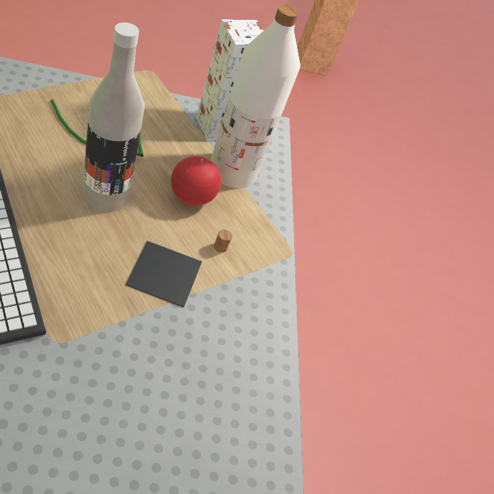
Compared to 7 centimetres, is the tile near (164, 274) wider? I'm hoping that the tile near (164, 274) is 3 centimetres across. yes
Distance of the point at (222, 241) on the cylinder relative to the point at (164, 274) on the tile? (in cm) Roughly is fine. roughly 11 centimetres
